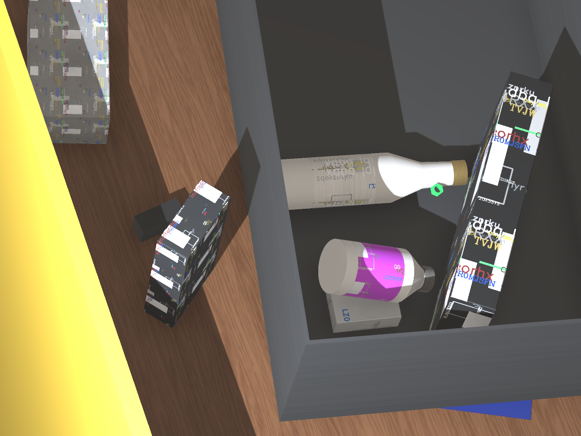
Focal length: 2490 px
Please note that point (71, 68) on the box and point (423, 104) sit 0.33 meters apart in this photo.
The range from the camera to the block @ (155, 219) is 2.19 meters.
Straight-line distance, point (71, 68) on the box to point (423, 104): 0.33 meters.
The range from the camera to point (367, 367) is 2.06 meters.
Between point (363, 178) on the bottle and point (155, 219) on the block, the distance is 0.19 meters.
